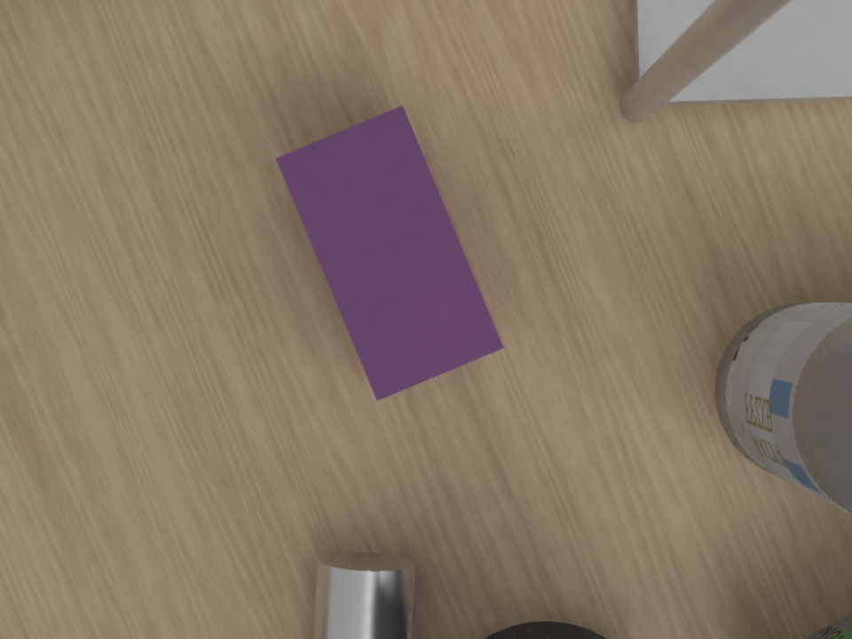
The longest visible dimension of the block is 0.065 meters.
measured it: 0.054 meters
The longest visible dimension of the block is 0.054 meters.
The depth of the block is 0.286 meters.
